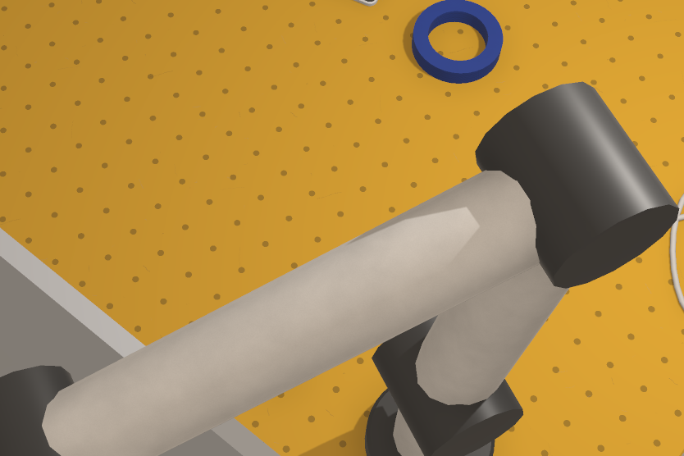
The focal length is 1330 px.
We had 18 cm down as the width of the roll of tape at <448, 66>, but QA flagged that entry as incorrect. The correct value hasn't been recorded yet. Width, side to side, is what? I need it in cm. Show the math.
Depth ≈ 168.4 cm
Edges: (412, 34), (500, 48)
Apparent size = √((500 − 412)² + (48 − 34)²) = 89 px
Physical size = depth × apparent size ÷ focal length = 168.4 × 89 ÷ 1330 = 11.3 cm
